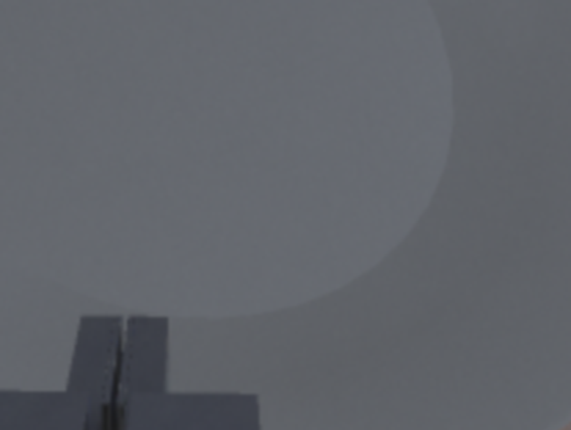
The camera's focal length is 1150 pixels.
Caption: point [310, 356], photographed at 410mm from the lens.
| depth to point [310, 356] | 410mm |
